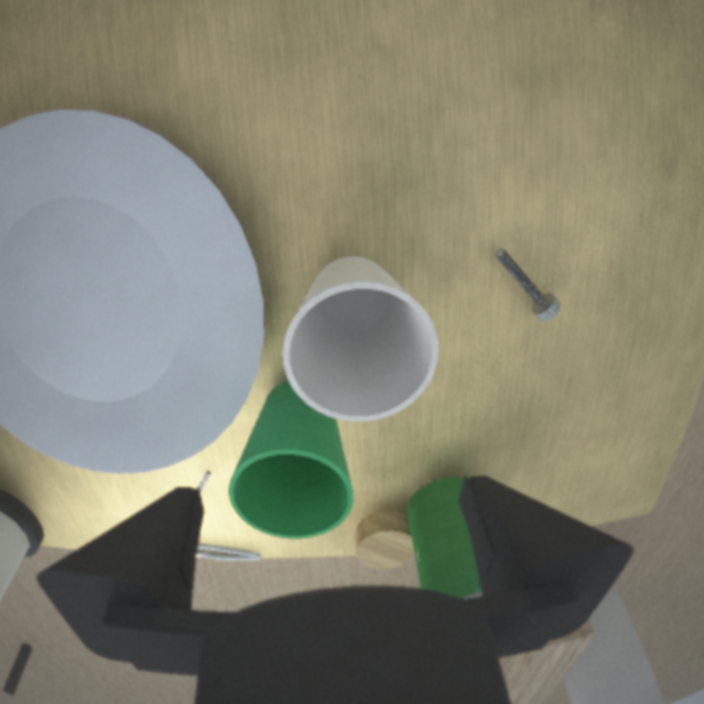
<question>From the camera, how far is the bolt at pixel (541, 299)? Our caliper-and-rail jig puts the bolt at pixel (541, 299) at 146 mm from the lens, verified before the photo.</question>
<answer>146 mm</answer>
